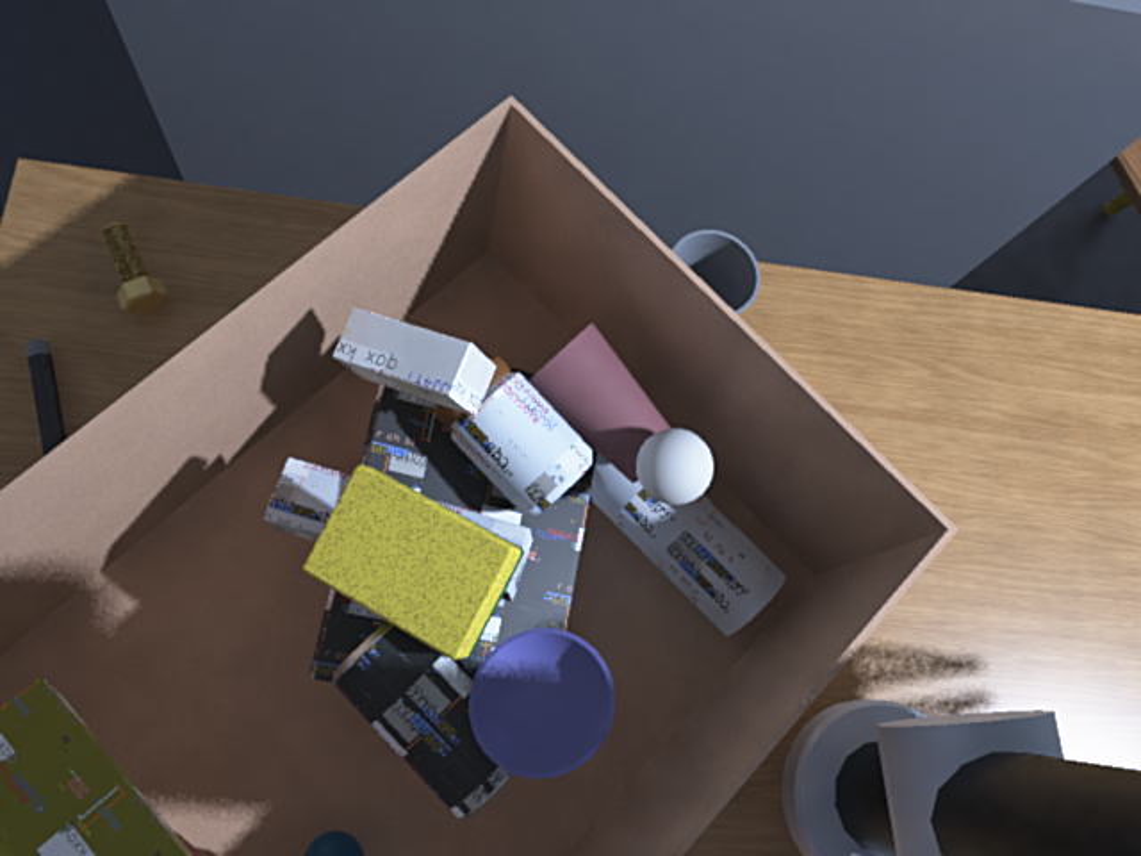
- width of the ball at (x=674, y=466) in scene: 49 millimeters
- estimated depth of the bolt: 779 millimeters
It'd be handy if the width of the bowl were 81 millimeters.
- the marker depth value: 750 millimeters
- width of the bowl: 87 millimeters
